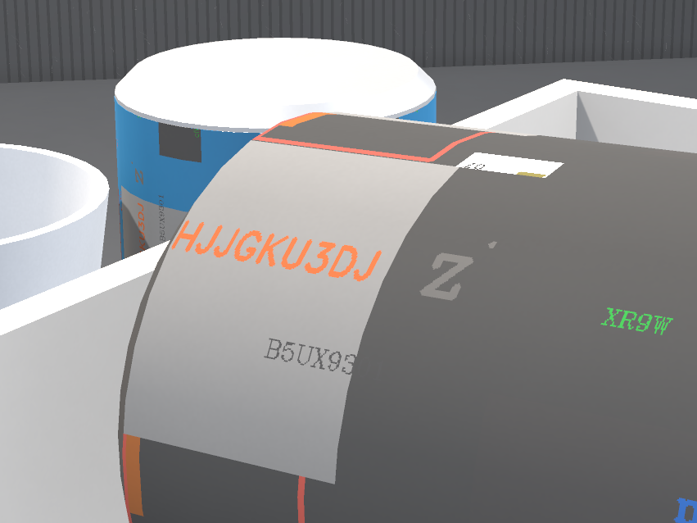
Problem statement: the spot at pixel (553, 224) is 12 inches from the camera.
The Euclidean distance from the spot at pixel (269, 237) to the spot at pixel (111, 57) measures 179 inches.
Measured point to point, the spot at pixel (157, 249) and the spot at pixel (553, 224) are 4 inches apart.
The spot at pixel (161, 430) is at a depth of 13 inches.
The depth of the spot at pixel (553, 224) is 12 inches.
